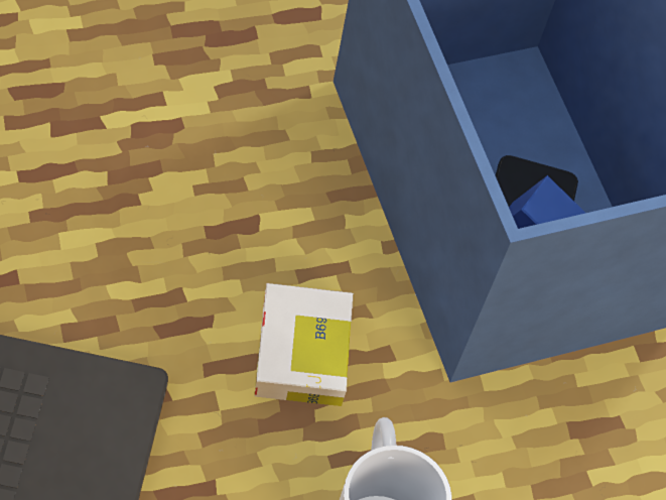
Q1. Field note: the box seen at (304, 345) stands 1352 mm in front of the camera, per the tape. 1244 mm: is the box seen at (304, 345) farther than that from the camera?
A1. yes

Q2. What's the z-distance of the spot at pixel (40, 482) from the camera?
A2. 1280 mm

